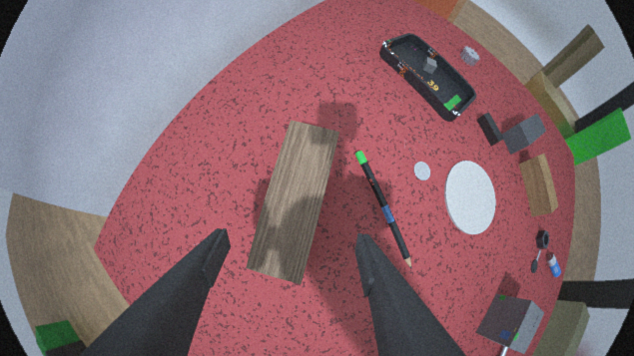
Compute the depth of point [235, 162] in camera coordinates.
around 23.1 centimetres
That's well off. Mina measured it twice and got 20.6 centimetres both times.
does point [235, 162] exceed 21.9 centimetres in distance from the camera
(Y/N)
N
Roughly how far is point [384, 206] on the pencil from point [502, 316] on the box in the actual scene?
around 21.6 centimetres
